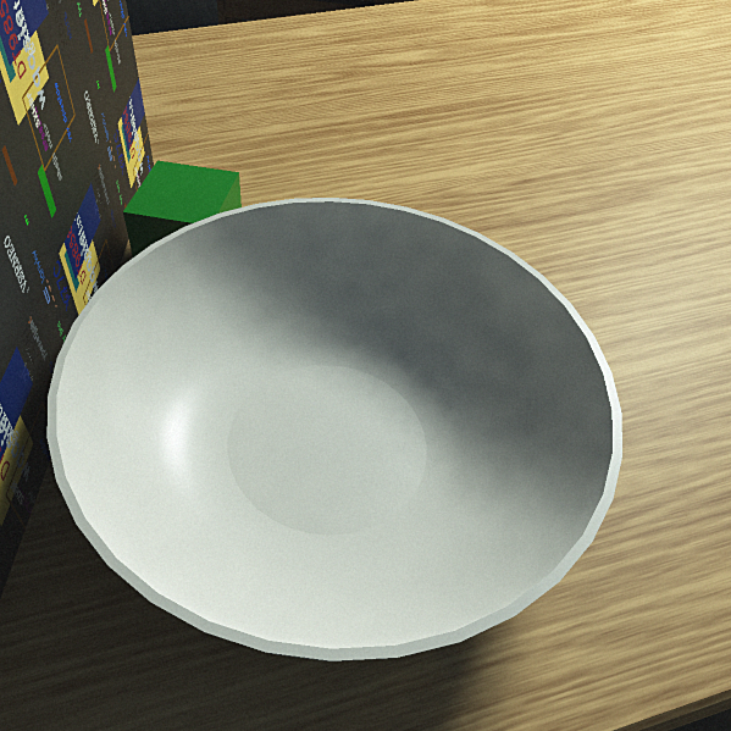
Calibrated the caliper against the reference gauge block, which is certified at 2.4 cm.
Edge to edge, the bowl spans 18.8 cm.
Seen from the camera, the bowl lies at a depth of 28.8 cm.
